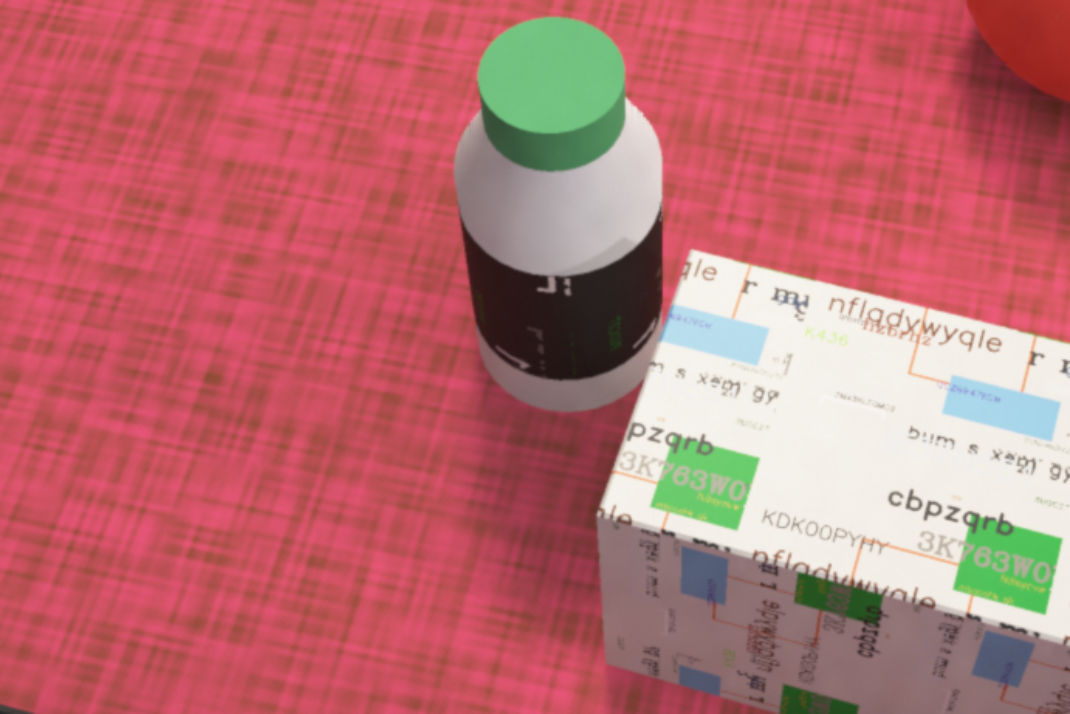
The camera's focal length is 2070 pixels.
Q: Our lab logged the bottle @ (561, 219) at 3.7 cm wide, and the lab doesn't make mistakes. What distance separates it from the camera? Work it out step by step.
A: Actual size = 3.7 cm (given)
Opposite edges: (460, 214), (661, 214)
Apparent size = 661 - 460 = 201 px
Distance from the camera = focal length * actual size / apparent size = 2070 * 3.7 / 201 = 38.1 cm
